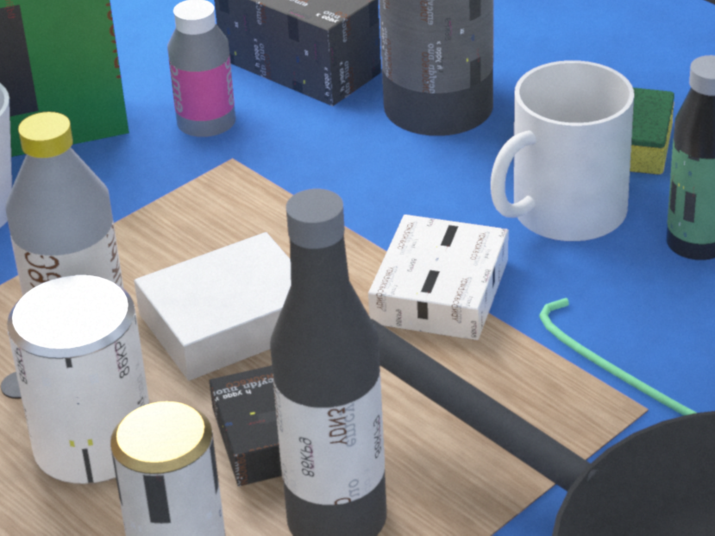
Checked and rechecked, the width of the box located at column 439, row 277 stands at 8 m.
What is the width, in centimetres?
About 8 centimetres, going by the photo. Is 8 m a typo?
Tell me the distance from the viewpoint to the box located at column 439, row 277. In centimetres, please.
121 centimetres
